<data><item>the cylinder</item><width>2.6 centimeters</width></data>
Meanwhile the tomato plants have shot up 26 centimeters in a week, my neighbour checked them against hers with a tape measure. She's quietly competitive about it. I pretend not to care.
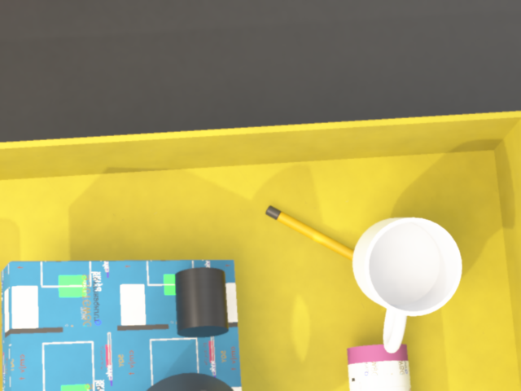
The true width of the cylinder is 2.6 centimeters.
